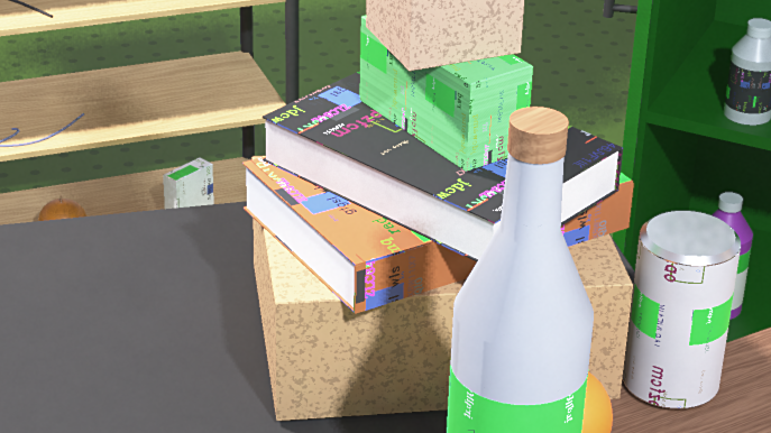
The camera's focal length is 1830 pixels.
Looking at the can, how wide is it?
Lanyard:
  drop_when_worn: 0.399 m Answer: Probably around 0.064 m.
